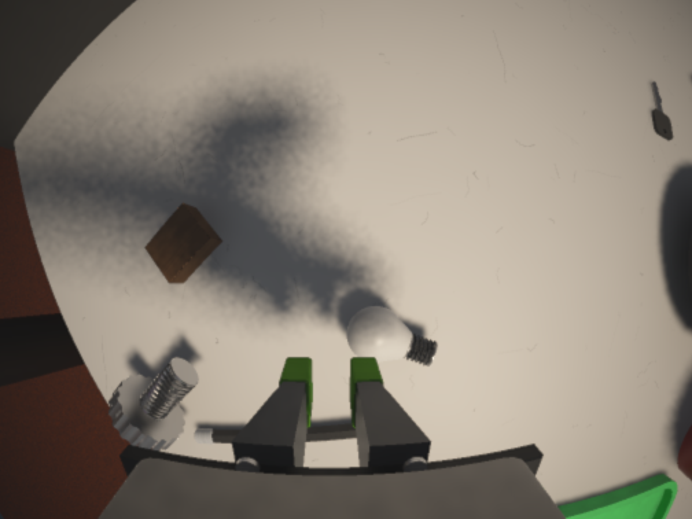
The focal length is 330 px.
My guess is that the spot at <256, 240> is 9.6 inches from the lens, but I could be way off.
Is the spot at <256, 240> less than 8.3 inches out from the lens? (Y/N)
Y
